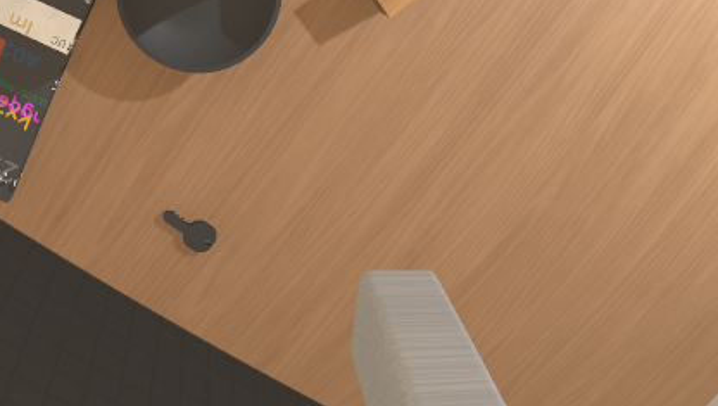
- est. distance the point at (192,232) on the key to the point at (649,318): 38.3 centimeters
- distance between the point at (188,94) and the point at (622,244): 33.9 centimeters
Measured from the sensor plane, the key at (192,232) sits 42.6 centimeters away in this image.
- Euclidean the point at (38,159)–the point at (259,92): 14.5 centimeters
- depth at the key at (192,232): 42.6 centimeters
